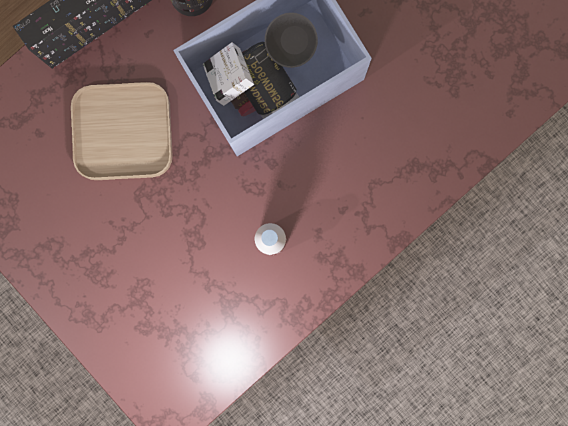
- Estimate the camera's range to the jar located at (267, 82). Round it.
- 2 meters.
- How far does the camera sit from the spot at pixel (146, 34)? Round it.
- I'd estimate 2.1 meters.
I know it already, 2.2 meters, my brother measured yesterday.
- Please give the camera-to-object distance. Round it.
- The stated value is 2.2 meters.
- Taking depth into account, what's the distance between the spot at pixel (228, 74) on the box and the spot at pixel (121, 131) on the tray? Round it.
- 0.3 meters
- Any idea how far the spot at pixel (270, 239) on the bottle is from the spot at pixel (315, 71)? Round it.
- 0.4 meters
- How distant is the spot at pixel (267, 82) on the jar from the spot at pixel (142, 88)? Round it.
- It comes to 0.3 meters.
